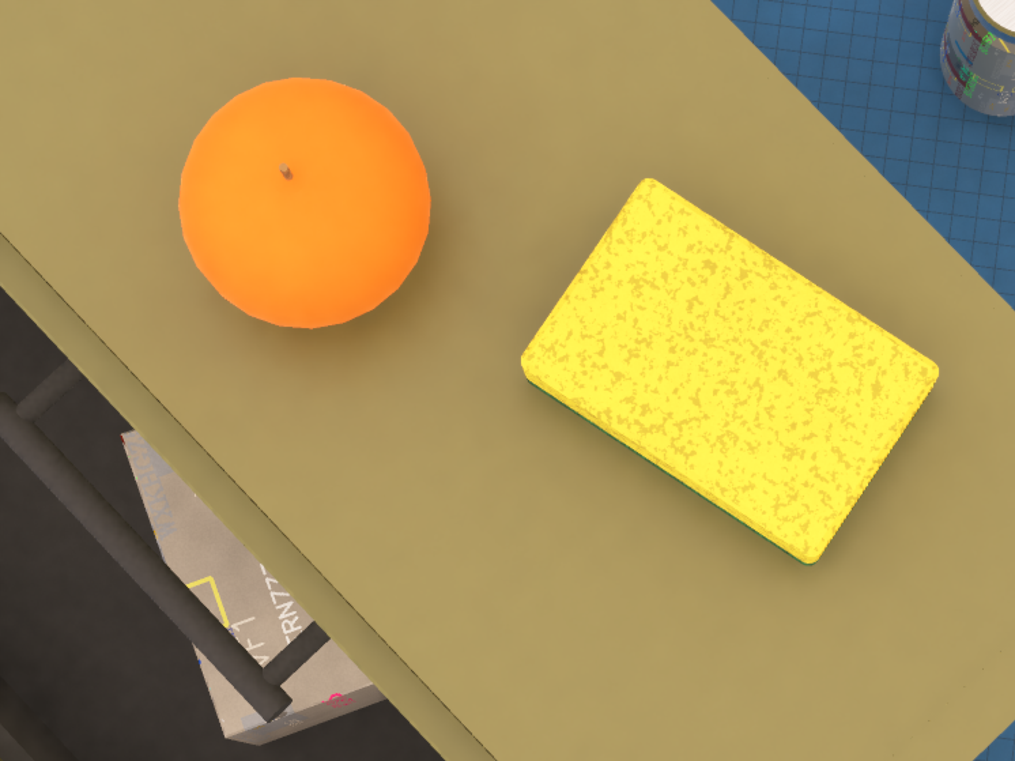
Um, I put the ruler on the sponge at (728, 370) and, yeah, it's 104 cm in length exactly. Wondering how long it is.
It looks closer to 104mm, so I'd double-check that 104 cm.
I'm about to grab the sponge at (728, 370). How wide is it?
70mm
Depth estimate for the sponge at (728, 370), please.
808mm
